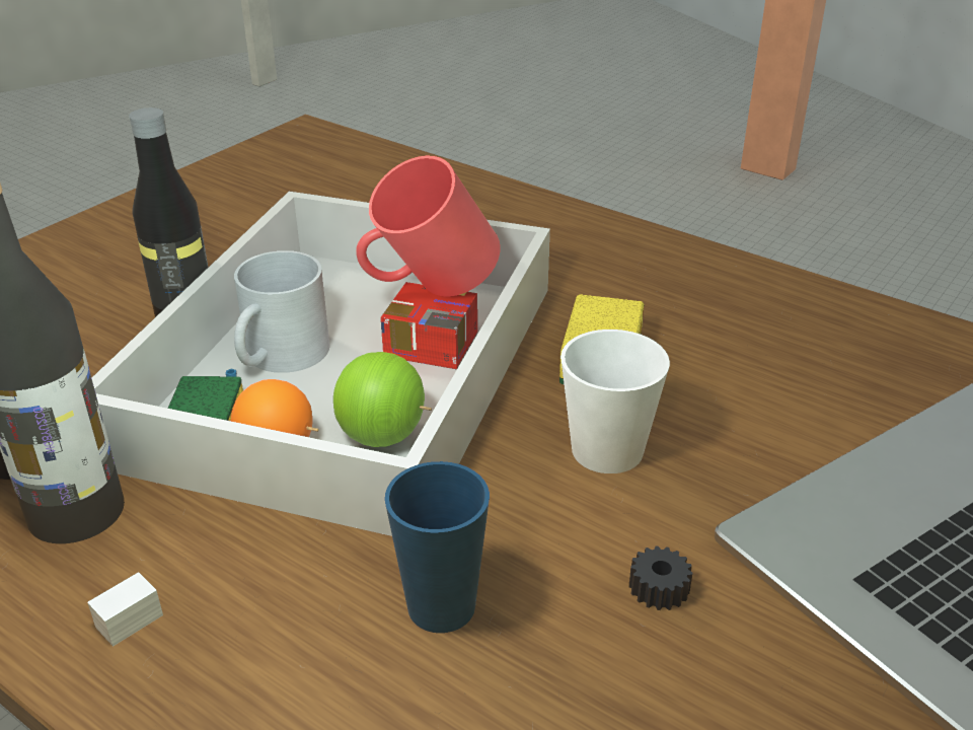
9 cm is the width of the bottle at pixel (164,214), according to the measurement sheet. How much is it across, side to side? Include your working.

Actual size ~ 9.0 cm (your figure)
No estimate is needed, so the answer is 9.0 cm.
